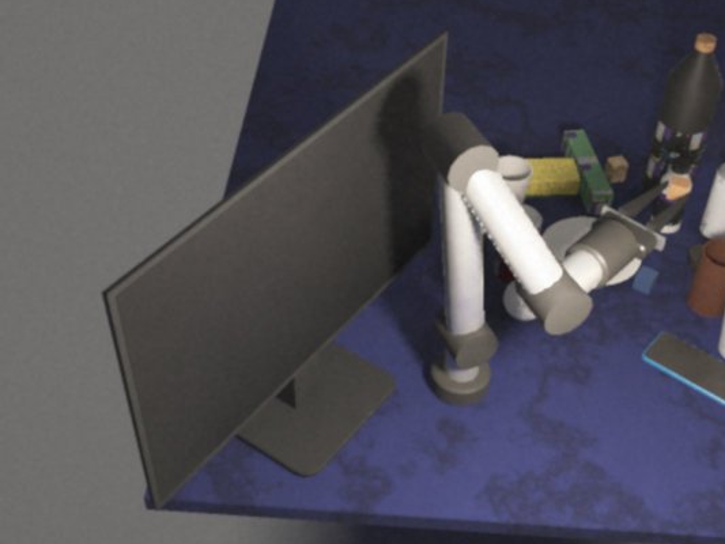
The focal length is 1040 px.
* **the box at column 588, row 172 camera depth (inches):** 71.7
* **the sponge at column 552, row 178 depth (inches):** 71.6
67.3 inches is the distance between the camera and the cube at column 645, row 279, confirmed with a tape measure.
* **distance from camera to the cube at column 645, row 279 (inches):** 67.3
